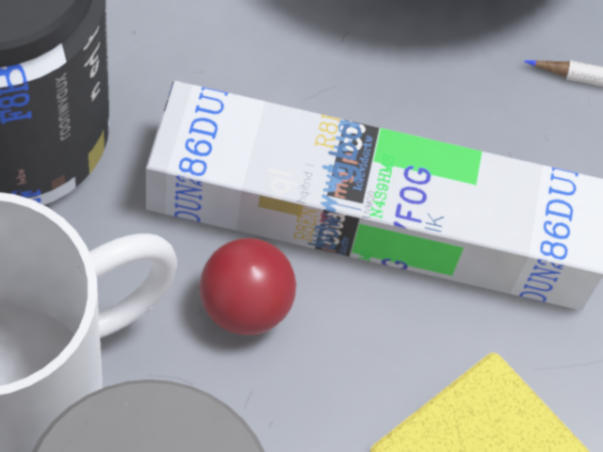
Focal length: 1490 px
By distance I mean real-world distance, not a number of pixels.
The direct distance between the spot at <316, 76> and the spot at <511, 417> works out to 19.2 cm.
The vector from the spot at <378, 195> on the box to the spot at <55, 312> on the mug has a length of 14.1 cm.
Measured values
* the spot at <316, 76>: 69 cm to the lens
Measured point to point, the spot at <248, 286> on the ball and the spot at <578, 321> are 15 cm apart.
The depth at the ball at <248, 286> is 59.3 cm.
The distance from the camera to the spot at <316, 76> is 69 cm.
